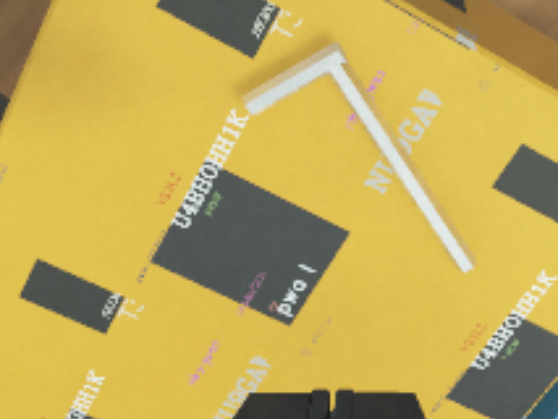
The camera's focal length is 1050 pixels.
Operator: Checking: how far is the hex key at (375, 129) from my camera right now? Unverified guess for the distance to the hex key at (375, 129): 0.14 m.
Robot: 0.157 m
